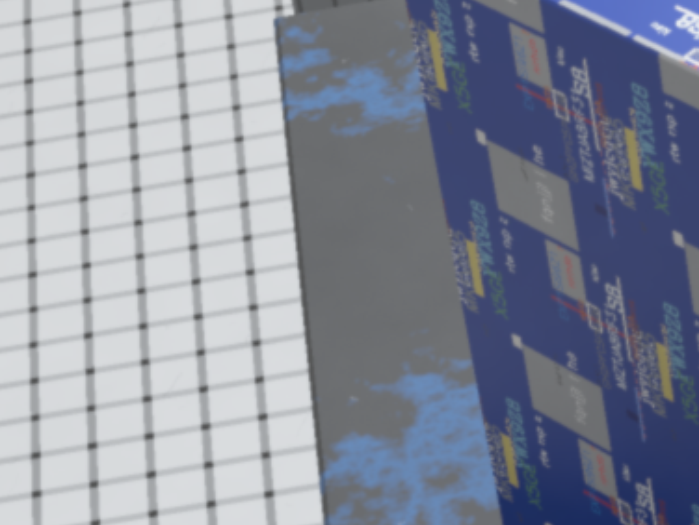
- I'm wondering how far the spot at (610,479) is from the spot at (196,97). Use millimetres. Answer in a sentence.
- As the crow flies, the spot at (196,97) to the spot at (610,479) is 1685 mm.
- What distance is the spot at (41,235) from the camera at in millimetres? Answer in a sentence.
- In camera coordinates, the spot at (41,235) has a depth of 2630 mm.
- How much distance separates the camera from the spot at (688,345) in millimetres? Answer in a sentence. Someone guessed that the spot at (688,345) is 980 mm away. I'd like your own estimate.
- The distance between the lens and the spot at (688,345) is 985 mm.
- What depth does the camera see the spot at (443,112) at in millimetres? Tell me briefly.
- The camera depth at the spot at (443,112) is 1012 mm.
